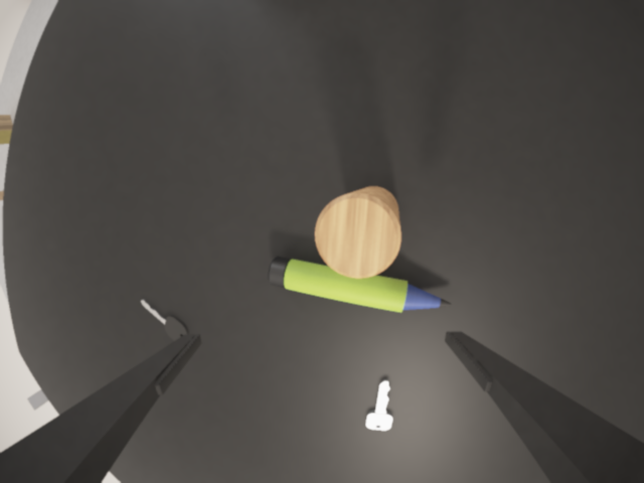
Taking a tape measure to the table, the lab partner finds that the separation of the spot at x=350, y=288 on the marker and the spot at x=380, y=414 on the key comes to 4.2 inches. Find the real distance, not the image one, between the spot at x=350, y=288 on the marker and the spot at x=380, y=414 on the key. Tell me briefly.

4.2 inches, going by the figure you gave.

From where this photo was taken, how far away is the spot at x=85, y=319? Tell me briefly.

10.4 inches from the camera.

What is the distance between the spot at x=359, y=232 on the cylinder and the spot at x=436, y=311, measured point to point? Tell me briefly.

Straight line: 3.9 inches.

